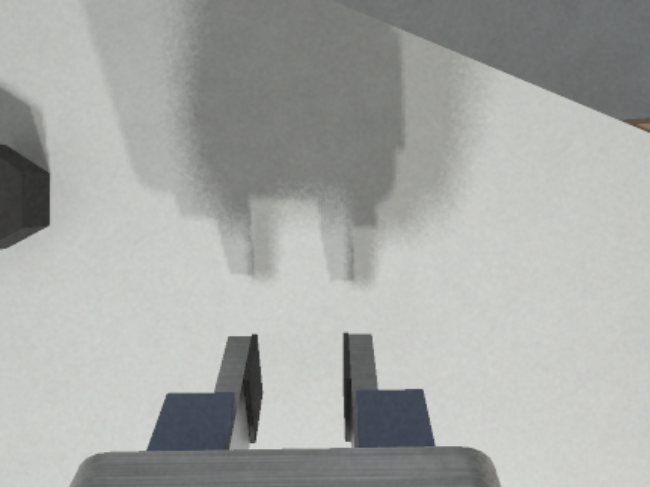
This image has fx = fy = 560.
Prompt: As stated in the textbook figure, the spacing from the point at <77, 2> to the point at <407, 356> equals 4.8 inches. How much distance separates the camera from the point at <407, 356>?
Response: Depth: 5.7 inches.

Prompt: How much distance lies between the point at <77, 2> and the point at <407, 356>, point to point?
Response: It comes to 4.8 inches.

